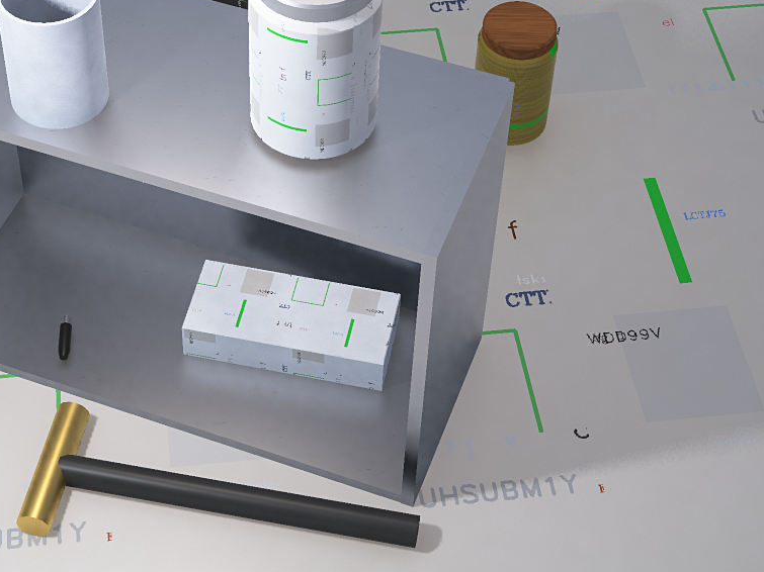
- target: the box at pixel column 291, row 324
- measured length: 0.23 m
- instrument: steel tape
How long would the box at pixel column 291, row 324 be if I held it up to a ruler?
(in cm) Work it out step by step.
Physical size = 23.0 cm (from the question)
So the length is 23.0 cm.
